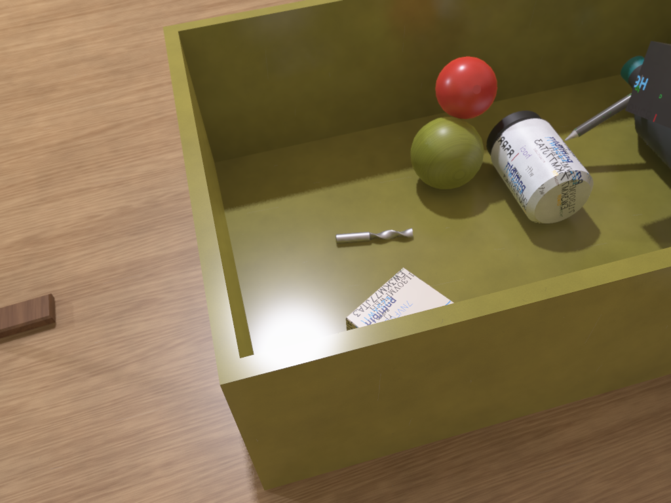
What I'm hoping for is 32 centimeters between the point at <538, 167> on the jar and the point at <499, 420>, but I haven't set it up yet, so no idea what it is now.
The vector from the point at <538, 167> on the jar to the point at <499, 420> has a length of 24.4 centimeters.
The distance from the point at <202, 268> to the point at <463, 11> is 43.2 centimeters.
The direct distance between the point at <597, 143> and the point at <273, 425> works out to 51.2 centimeters.
